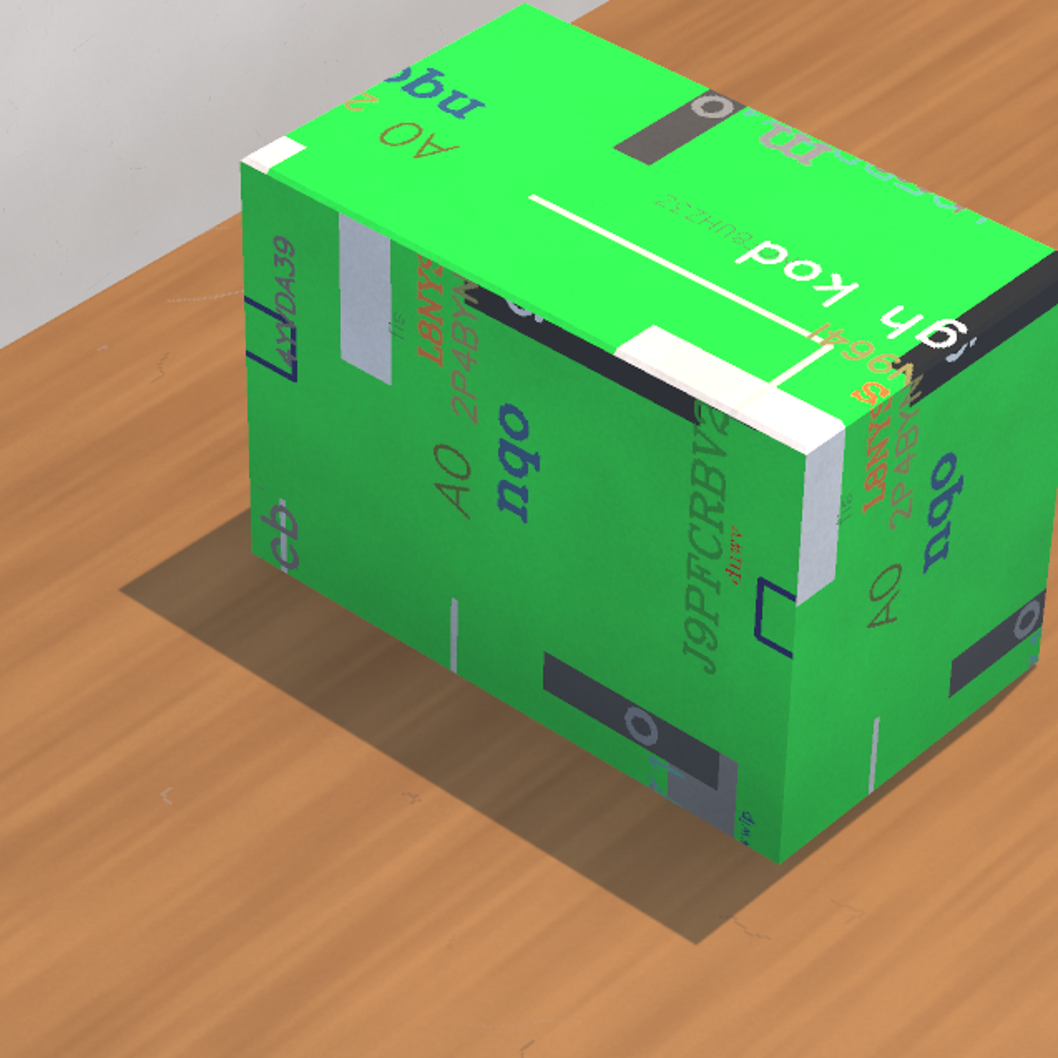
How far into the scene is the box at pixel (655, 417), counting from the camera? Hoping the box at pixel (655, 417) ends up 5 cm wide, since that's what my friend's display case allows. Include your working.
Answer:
True size ≈ 14.2 cm
Opposite edges: (243, 243), (1042, 615)
Size in pixels = √((1042 − 243)² + (615 − 243)²) = 881 px
Focal length ≈ 4160 px
Distance = focal length × true size / size in pixels = 4160 × 14.2 / 881 = 67.1 cm
